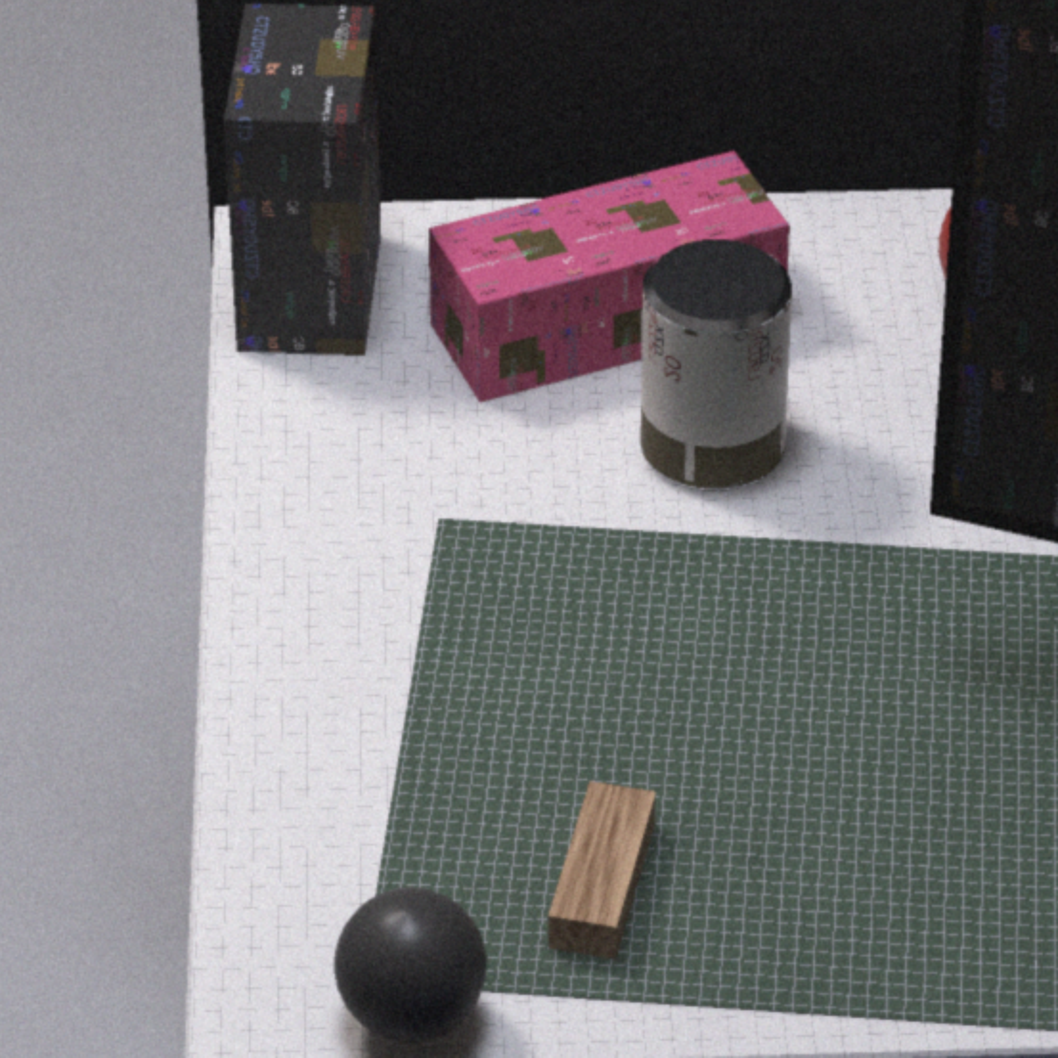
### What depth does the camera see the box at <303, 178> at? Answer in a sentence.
The box at <303, 178> is at a depth of 2.25 metres.

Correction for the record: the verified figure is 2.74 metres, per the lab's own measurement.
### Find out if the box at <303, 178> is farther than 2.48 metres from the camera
Yes.

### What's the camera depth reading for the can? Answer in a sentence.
Relative to the camera, the can sits at a depth of 2.65 metres.

